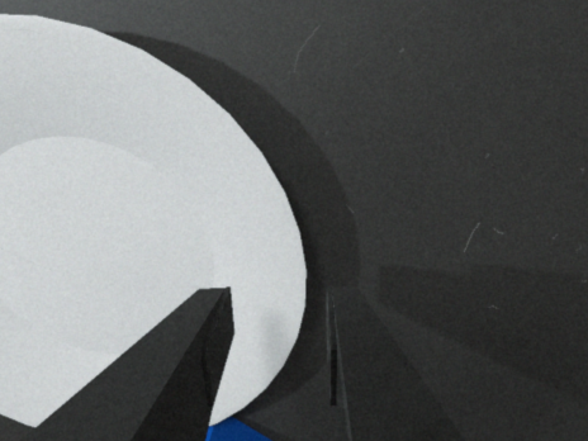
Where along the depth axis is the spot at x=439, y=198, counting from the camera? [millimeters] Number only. 149
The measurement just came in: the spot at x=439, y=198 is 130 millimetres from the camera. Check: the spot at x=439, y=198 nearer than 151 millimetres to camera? yes
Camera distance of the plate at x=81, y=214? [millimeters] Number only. 139
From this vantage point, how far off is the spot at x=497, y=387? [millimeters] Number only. 159
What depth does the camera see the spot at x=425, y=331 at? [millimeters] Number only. 151
